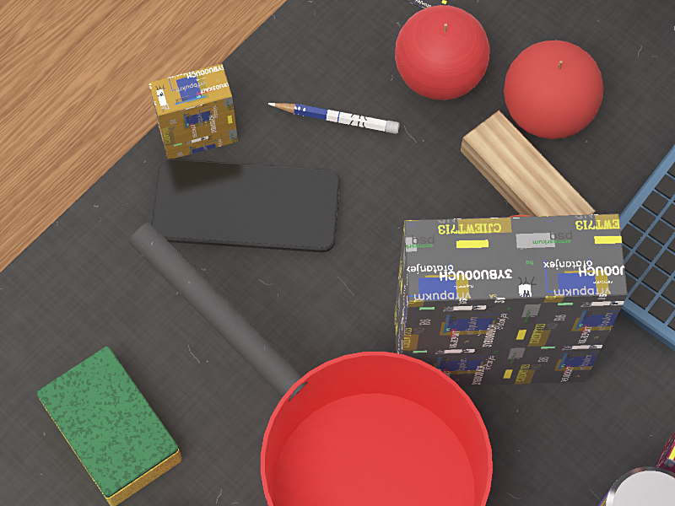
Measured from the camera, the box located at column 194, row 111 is 128.8 cm away.
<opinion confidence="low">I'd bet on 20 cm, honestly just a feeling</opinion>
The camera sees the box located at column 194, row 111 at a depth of 128.8 cm.
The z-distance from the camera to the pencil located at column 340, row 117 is 136.1 cm.
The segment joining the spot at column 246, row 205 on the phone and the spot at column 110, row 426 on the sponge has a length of 22.6 cm.
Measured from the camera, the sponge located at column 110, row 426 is 122.9 cm away.
